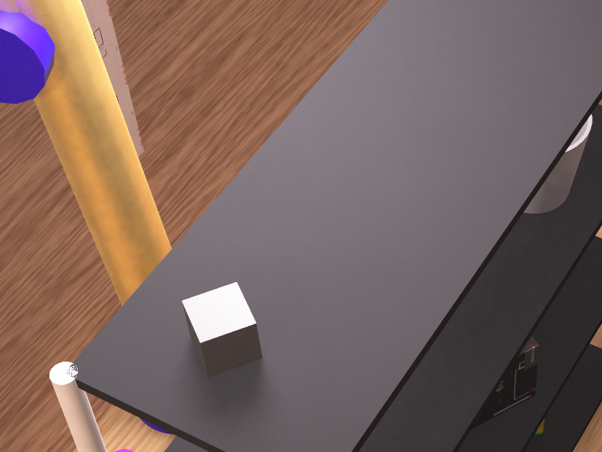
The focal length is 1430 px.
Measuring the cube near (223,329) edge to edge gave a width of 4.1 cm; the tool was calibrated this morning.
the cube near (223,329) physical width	4.1 cm
